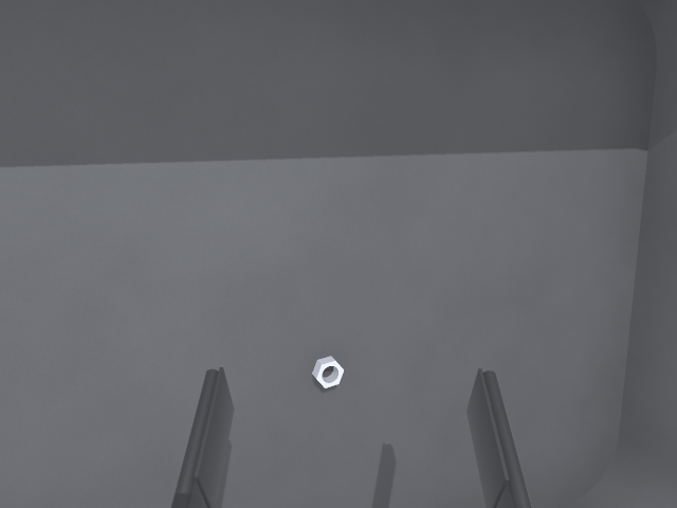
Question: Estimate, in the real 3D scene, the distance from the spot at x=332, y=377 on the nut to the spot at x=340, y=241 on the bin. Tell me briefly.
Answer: Somewhere around 2 inches.

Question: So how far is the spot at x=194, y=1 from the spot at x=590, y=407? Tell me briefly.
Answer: About 9.8 inches, straight-line.

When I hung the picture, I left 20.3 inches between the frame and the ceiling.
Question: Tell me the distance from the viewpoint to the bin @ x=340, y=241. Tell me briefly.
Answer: Estimated at 7.1 inches.

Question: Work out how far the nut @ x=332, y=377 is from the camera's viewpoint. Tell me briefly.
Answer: Approximately 7.4 inches.

